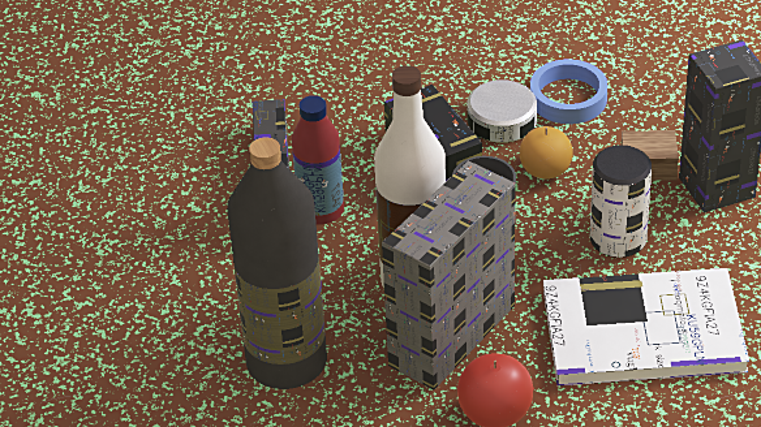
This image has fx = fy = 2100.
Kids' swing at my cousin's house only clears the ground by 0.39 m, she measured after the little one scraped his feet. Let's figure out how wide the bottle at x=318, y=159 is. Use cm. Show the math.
Depth ≈ 238.5 cm
Edge pixels: (293, 161), (338, 158)
Size in pixels = √((338 - 293)² + (161 - 158)²) = 45 px
True size = depth × size in pixels / focal length = 238.5 × 45 / 2100 = 5.1 cm
